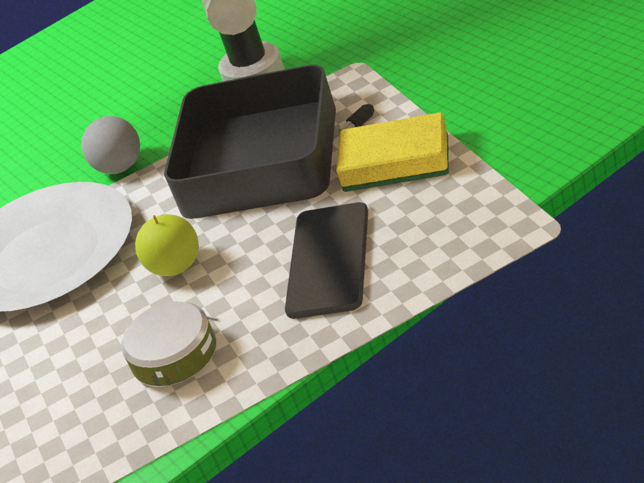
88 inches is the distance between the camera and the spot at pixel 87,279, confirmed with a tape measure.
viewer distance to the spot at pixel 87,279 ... 88 inches.
